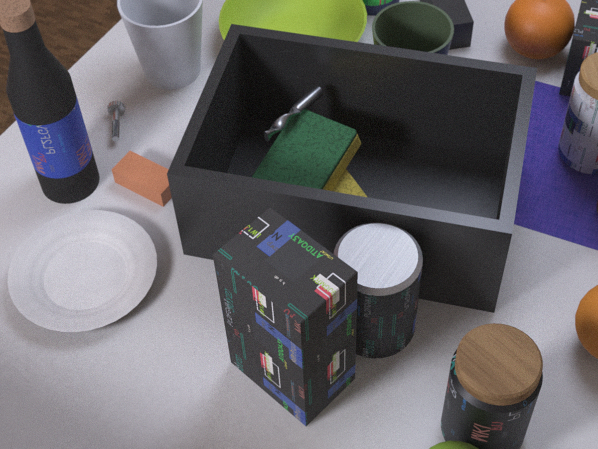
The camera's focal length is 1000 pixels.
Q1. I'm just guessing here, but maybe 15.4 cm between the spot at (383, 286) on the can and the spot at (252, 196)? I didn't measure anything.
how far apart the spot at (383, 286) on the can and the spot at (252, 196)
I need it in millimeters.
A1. approx. 145mm

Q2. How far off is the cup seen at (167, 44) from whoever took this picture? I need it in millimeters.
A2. approx. 1043mm

